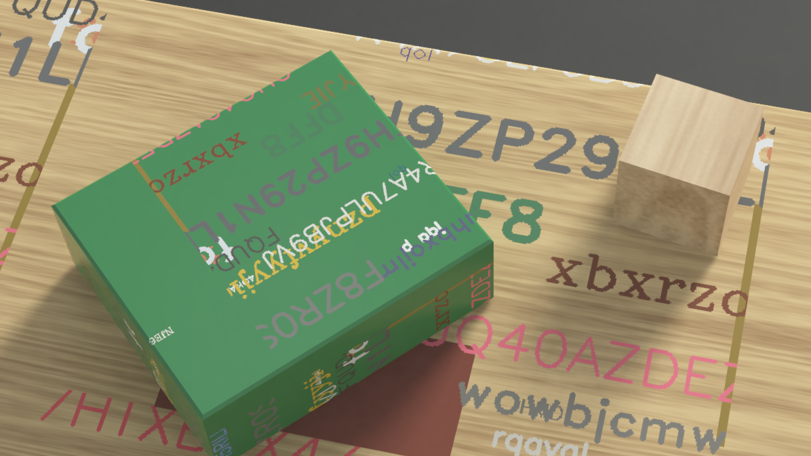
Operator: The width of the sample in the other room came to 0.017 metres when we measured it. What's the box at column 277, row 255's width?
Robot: Around 0.084 metres, I'd say.
